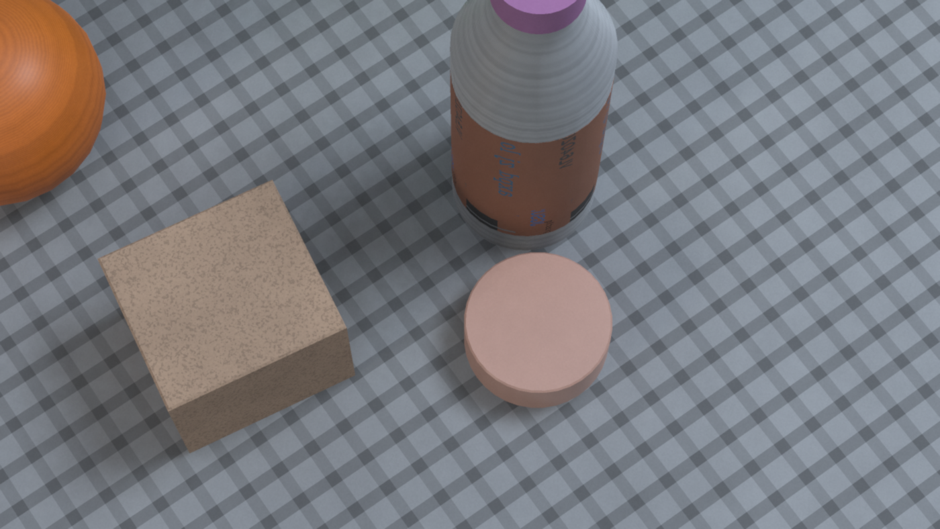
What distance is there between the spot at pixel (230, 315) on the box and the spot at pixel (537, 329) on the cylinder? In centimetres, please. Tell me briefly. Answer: approx 11.1 cm
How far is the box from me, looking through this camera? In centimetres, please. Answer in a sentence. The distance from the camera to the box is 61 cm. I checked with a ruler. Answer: It's 61 cm away.
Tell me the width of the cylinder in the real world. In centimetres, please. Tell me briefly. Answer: 4.8 cm
